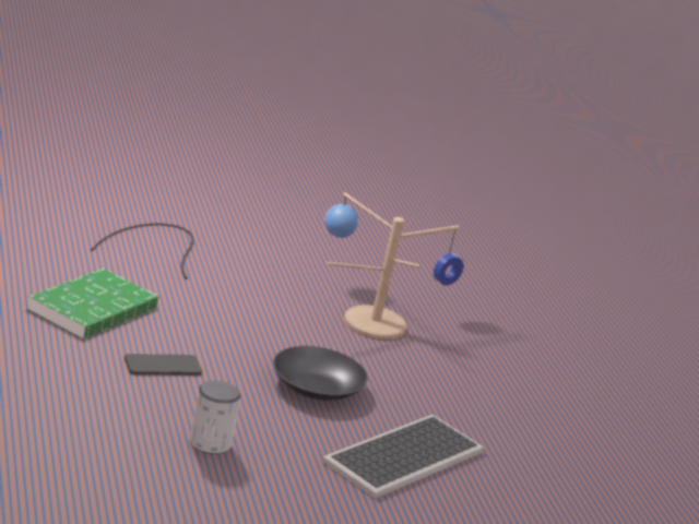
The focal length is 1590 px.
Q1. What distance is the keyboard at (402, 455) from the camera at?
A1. 285 cm.

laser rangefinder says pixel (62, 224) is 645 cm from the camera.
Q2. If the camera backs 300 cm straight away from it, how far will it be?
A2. 945 cm.

